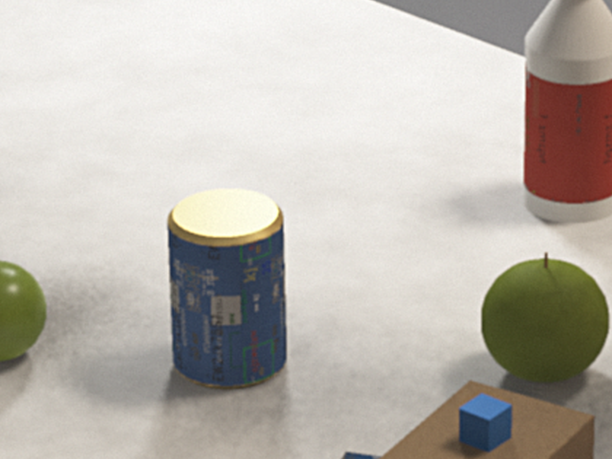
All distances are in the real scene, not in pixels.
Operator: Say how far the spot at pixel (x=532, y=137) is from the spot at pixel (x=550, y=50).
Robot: 7 centimeters.
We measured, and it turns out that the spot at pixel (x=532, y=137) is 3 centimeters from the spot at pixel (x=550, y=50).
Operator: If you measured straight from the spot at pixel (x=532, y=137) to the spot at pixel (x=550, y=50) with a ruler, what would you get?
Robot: 3 centimeters.
